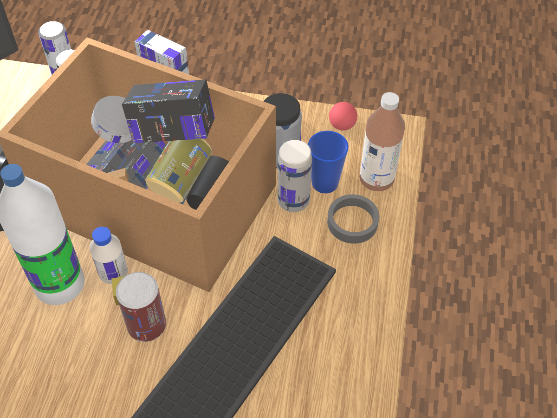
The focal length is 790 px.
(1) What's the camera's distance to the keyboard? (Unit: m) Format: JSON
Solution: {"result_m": 1.31}
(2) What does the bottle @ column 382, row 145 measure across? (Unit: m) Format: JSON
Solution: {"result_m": 0.07}
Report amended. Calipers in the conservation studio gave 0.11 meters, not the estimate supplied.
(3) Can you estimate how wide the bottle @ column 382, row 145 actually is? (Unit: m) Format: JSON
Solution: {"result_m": 0.11}
